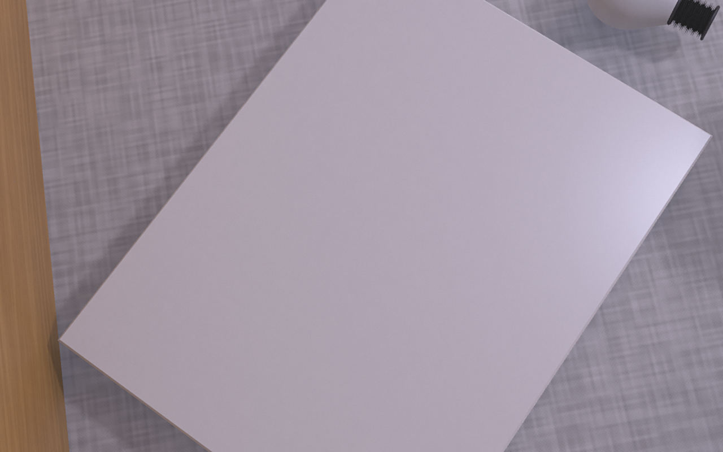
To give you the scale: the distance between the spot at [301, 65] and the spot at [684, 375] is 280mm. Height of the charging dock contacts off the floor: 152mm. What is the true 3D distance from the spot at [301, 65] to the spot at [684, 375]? From what you told me, 280mm.
